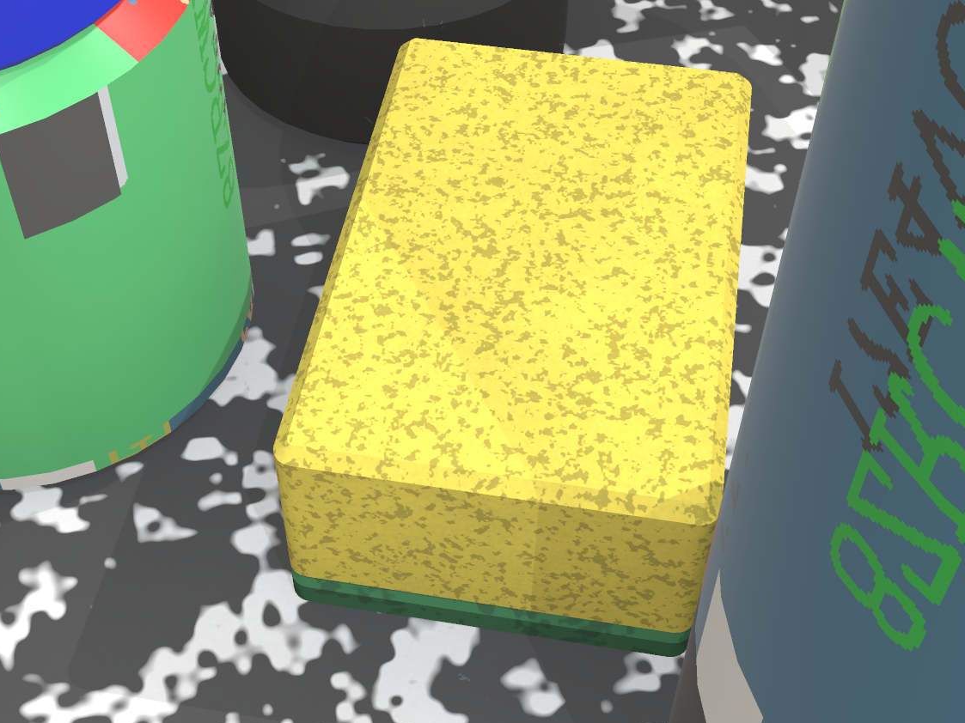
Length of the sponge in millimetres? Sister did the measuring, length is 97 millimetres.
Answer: You said it's 97 millimetres.
